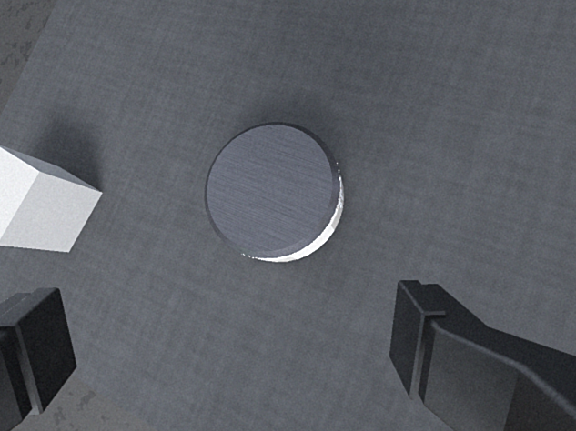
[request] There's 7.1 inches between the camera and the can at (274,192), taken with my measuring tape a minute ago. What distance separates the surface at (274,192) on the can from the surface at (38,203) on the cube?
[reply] about 5.9 inches
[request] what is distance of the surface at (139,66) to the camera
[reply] about 10.3 inches
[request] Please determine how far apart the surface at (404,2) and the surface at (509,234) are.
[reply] about 6.3 inches
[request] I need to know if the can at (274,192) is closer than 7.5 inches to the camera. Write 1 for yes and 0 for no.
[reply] 1
